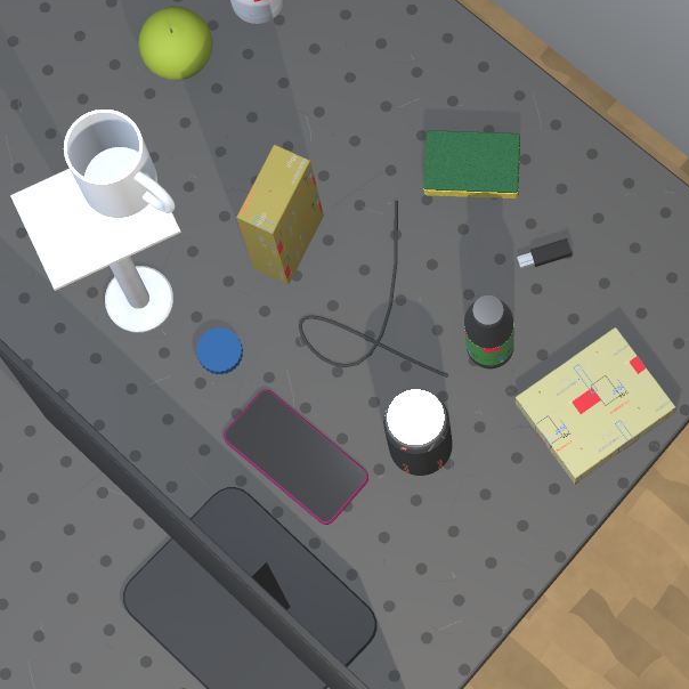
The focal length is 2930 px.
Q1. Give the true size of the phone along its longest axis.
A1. 0.14 metres

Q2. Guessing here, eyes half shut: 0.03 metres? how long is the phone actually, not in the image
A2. 0.14 metres

